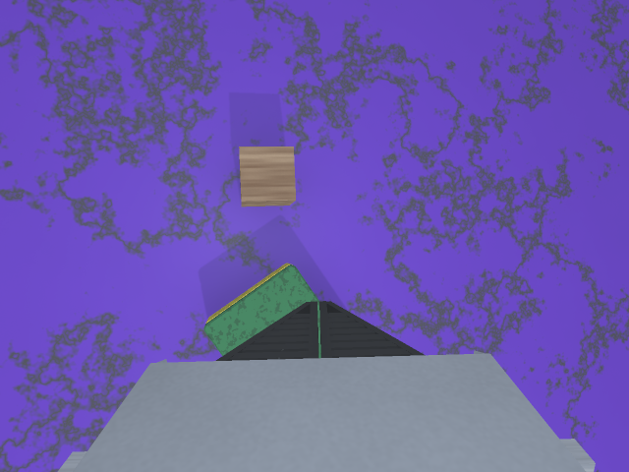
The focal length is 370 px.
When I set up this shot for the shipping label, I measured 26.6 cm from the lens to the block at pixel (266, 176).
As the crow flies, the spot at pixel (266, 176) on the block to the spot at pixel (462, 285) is 20.1 cm.
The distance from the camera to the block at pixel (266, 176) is 26.6 cm.
